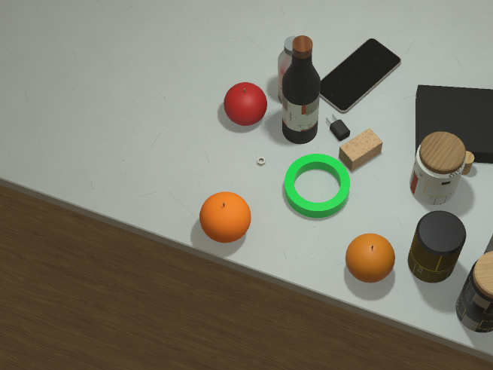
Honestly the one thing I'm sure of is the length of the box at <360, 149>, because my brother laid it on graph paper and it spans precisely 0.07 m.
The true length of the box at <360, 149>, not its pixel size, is 0.07 m.
